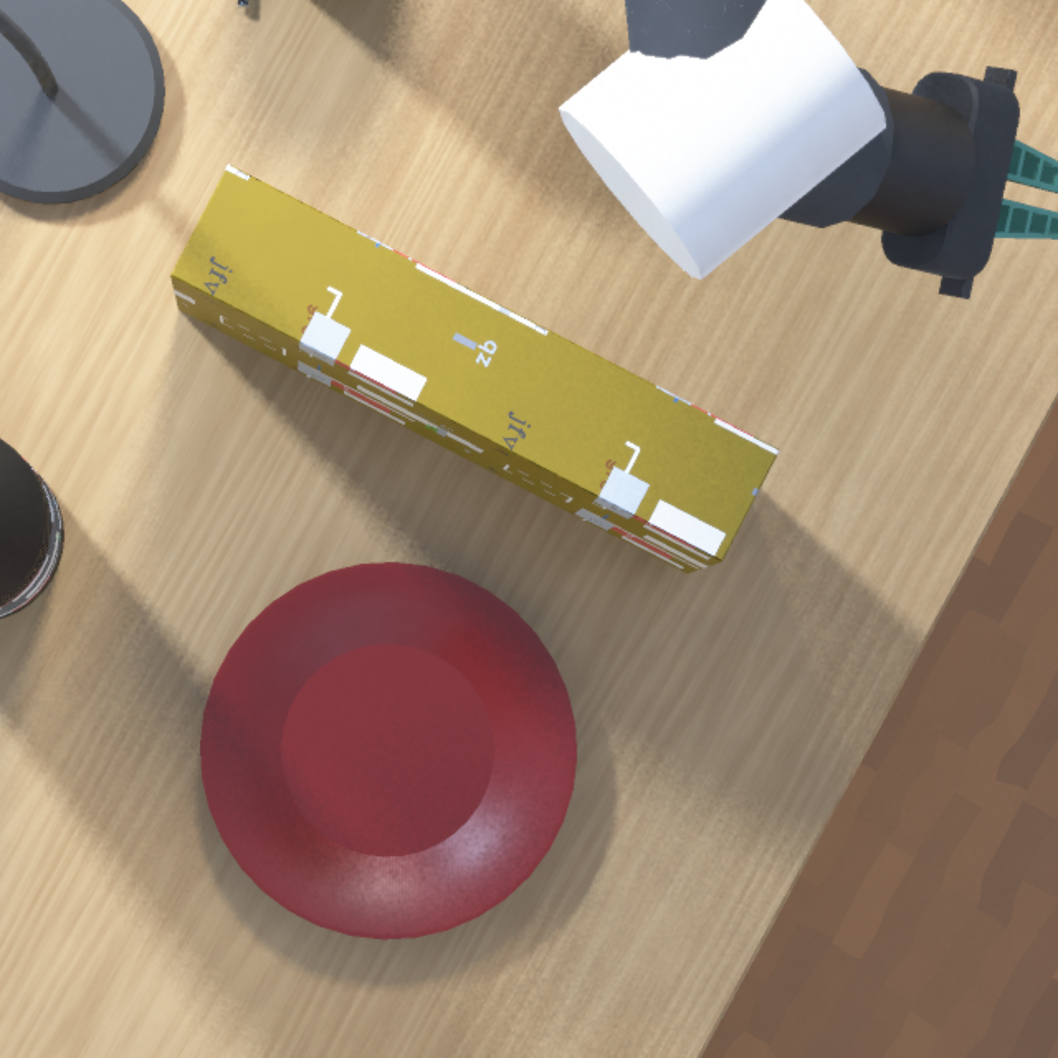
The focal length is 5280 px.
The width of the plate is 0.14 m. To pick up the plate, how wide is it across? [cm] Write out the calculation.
True size = 14.0 cm (as stated)
There's nothing to calculate: the width is 14.0 cm.
